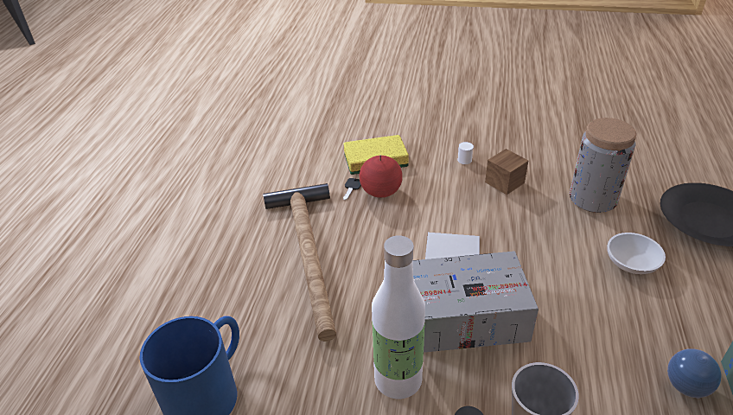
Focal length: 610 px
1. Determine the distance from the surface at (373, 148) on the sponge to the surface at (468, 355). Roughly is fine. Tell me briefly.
roughly 46 cm
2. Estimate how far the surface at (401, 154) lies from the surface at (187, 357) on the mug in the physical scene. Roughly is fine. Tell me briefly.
That's roughly 52 cm.
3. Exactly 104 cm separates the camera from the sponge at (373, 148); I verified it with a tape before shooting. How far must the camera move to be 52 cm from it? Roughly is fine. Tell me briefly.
That would be 52 cm.
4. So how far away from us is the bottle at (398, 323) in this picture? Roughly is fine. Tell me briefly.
It's 61 cm away.
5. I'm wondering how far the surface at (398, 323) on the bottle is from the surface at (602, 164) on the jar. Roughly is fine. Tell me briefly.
44 cm
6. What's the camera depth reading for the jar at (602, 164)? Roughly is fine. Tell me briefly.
87 cm from the camera.
